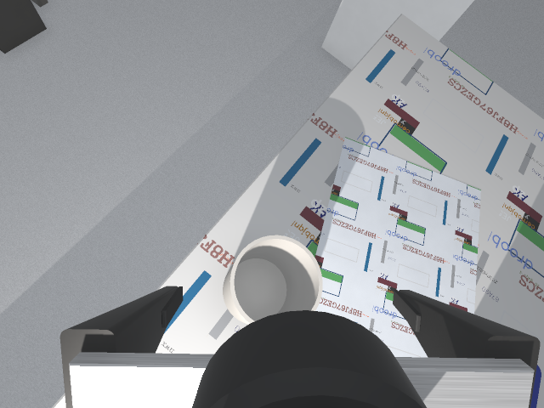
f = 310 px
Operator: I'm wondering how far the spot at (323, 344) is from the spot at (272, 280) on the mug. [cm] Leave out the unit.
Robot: 27.8
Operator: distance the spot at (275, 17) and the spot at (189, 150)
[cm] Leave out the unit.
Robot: 82.3
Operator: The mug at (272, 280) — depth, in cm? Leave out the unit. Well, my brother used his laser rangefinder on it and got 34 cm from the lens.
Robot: 34
